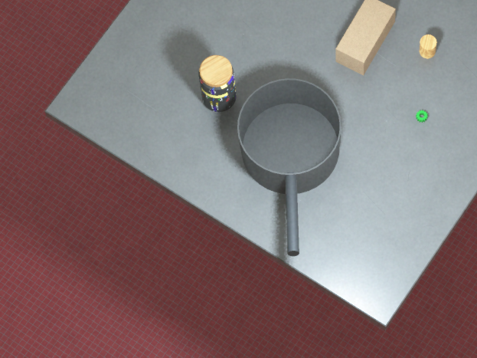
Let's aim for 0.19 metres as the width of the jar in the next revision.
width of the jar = 0.07 metres
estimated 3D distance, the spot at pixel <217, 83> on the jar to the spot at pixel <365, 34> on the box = 0.33 metres
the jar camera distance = 4.27 metres
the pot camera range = 4.37 metres
